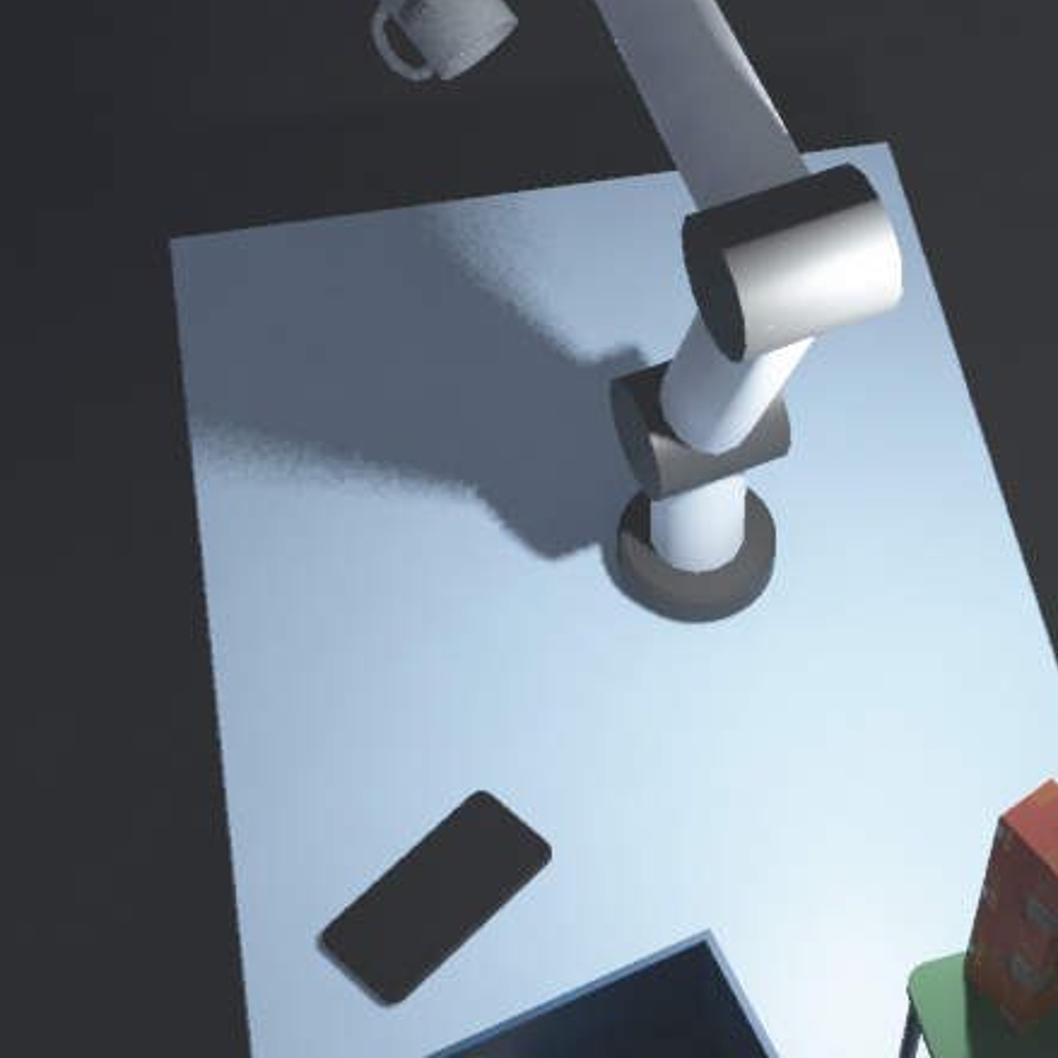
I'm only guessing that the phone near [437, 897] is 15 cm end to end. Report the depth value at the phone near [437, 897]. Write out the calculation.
Physical size ≈ 15.9 cm
Edge pixels: (355, 972), (519, 817)
Size in the image = √((519 − 355)² + (972 − 817)²) = 226 px
Focal length ≈ 2500 px
Distance = focal length × physical size / size in the image = 2500 × 15.9 / 226 = 175.9 cm
